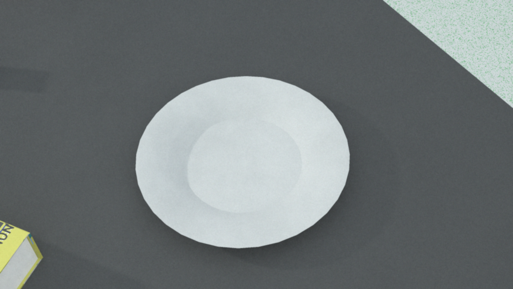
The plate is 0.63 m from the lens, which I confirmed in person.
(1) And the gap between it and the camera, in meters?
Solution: You said it's 0.63 m.
